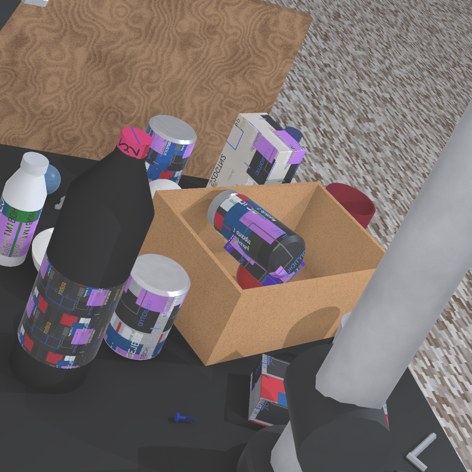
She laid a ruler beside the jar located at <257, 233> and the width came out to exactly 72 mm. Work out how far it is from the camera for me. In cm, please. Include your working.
Real size = 7.2 cm (as stated)
Edges: (242, 249), (270, 214)
Size in the image = sqrt((270 - 242)^2 + (249 - 214)^2) = 45 px
Focal length: about 930 px
Distance from the camera = focal length * real size / size in the image = 930 * 7.2 / 45 = 148.8 cm
